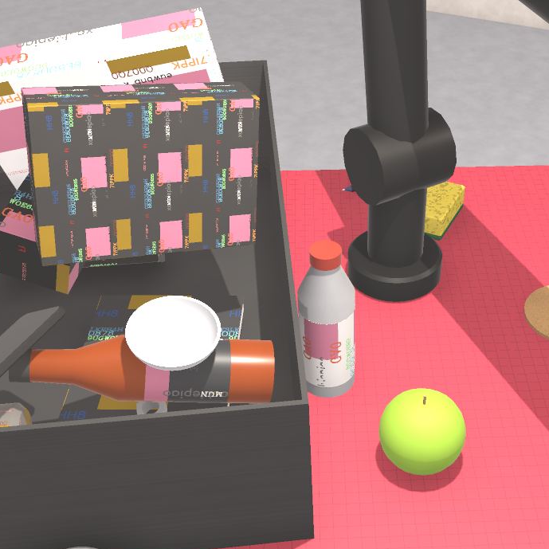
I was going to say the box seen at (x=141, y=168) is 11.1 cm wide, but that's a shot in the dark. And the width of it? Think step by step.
Depth ≈ 80.7 cm
Edge pixels: (30, 177), (257, 155)
Size in the image = √((257 - 30)² + (177 - 155)²) = 228 px
Focal length ≈ 880 px
Physical size = depth × size in the image / focal length = 80.7 × 228 / 880 = 20.9 cm
